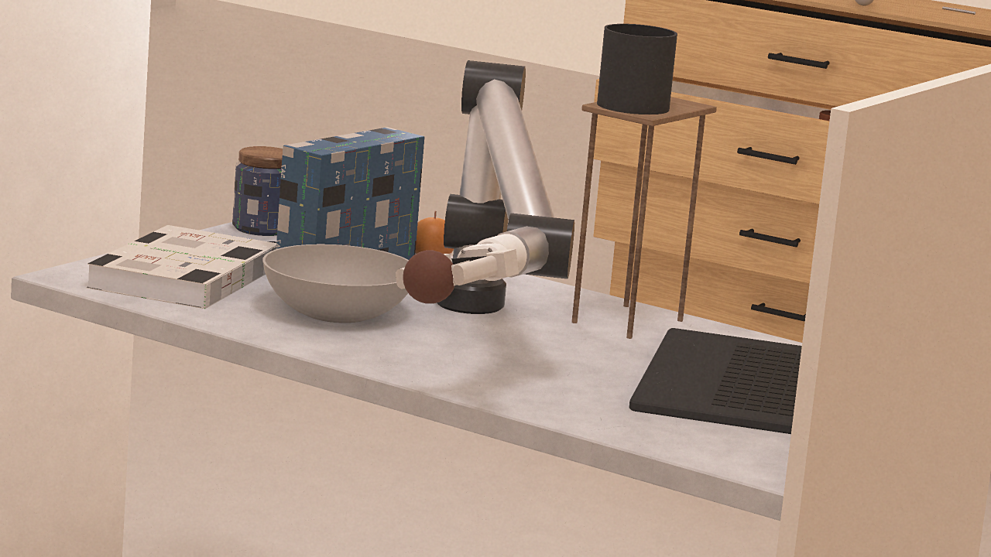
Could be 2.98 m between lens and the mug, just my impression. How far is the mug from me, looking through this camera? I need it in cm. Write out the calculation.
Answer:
Real size: about 8.7 cm
Endpoints: (601, 65), (673, 72)
Apparent size = sqrt((673 - 601)^2 + (72 - 65)^2) = 72 px
Focal length: about 2560 px
Distance from the camera = focal length * real size / apparent size = 2560 * 8.7 / 72 = 309.3 cm
